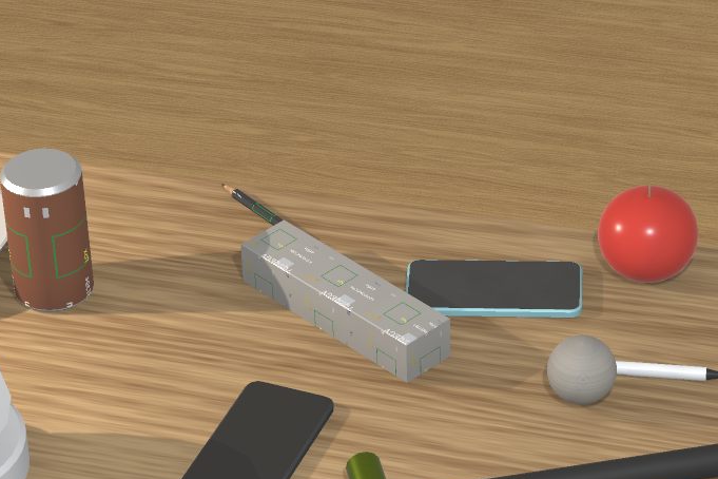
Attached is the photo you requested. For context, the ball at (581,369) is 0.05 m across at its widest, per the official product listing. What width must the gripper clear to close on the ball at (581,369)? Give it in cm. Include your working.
True size = 5.0 cm (as stated)
There's nothing to calculate: the width is 5.0 cm.
